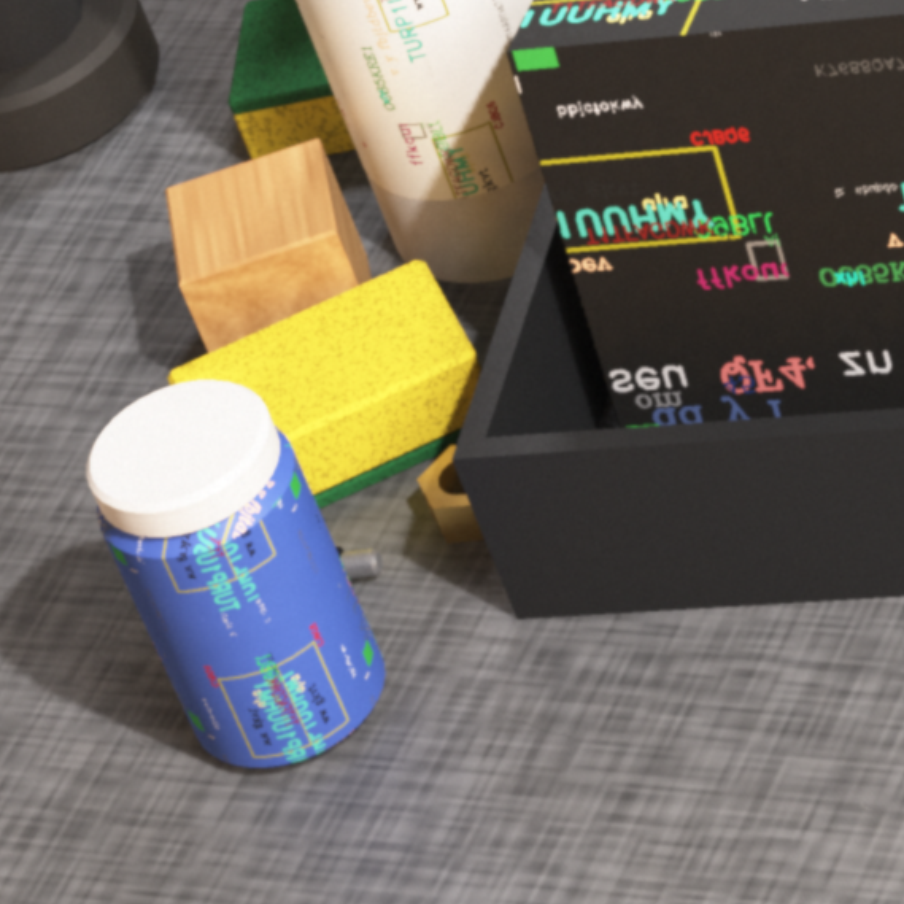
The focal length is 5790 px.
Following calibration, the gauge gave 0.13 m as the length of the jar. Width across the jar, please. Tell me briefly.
0.07 m wide.
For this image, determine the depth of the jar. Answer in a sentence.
The depth is 1.83 m.
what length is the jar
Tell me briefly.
0.13 m, as you mentioned.
